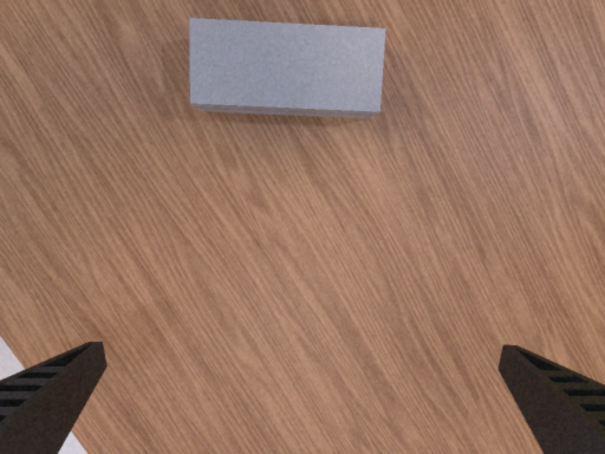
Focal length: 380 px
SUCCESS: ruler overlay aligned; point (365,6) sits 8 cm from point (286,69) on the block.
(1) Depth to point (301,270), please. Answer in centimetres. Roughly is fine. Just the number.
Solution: 29
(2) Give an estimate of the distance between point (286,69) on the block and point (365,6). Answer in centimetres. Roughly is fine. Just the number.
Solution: 8
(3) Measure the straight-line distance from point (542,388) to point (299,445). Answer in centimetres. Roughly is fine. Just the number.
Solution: 26
